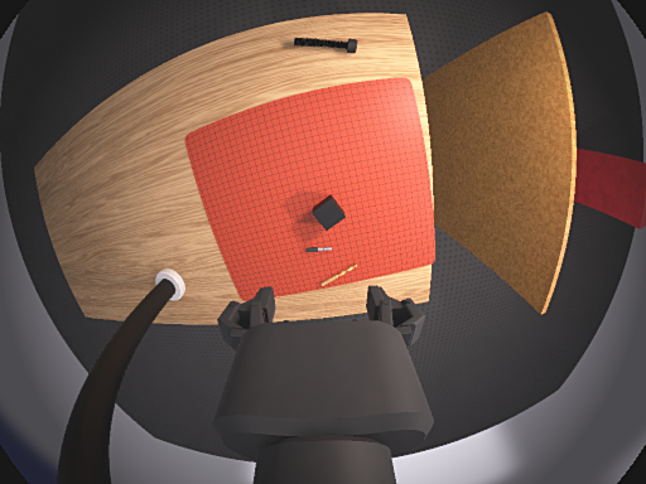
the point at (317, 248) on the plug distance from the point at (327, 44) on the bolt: 416 millimeters
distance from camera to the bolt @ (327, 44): 336 millimeters
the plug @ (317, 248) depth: 496 millimeters
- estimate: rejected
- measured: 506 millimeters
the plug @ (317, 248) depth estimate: 506 millimeters
